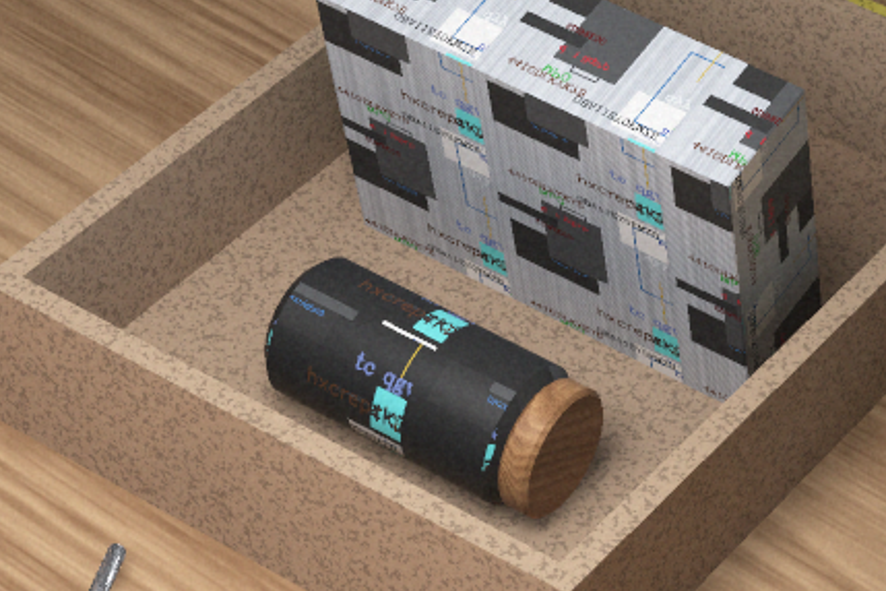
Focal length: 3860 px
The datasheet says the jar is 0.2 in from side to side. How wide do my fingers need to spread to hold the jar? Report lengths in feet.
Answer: It looks closer to 0.2 ft, so I'd double-check that 0.2 in.
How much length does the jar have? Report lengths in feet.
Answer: About 0.5 ft, I think.
